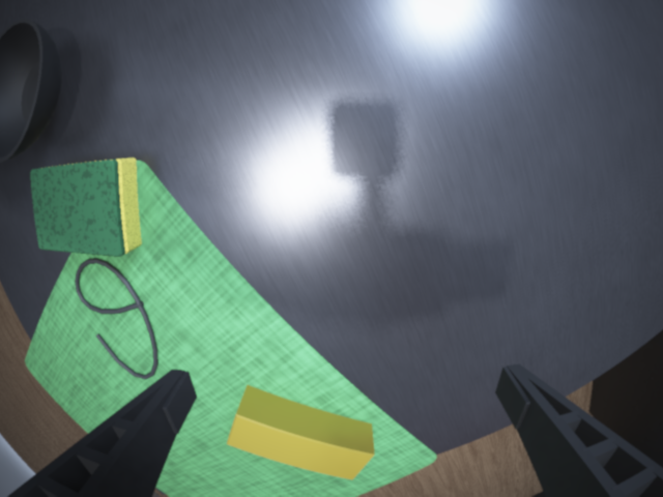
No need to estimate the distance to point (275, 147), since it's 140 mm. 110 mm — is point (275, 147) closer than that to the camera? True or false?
False.
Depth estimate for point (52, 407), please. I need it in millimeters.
~1163 mm.
